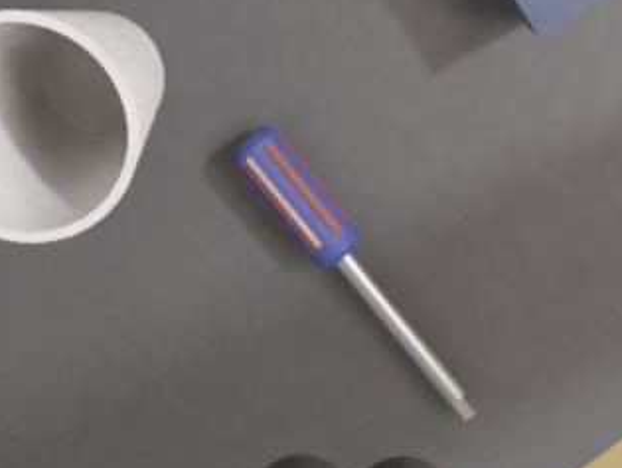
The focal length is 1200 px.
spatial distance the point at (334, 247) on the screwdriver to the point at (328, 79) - 2.5 inches
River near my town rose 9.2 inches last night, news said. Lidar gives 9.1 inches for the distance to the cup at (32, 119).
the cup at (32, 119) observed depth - 9.1 inches
